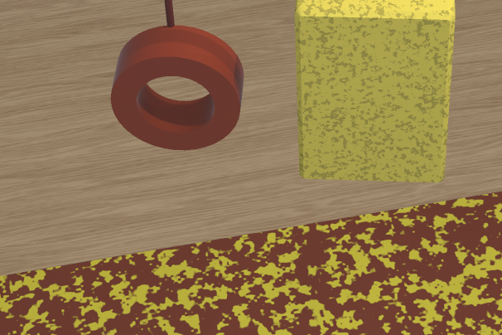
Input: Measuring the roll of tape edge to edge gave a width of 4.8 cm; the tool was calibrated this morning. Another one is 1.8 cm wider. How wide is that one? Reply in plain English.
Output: That comes to 6.6 cm.
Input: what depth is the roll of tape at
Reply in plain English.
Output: The depth of the roll of tape is 55.6 cm.
